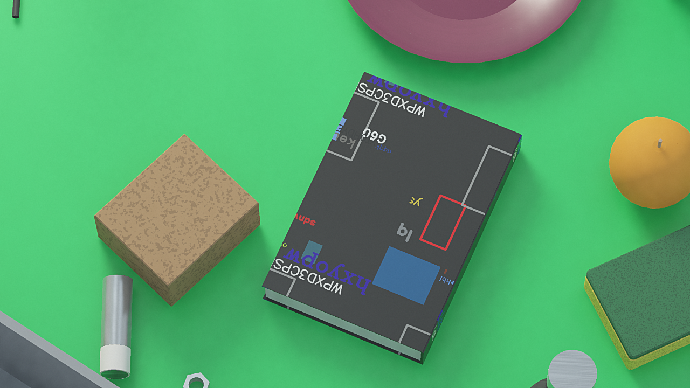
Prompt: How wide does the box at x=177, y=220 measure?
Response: 0.09 metres

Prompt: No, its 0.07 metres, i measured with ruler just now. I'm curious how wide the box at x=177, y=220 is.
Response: 0.07 metres

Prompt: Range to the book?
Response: 1.6 metres

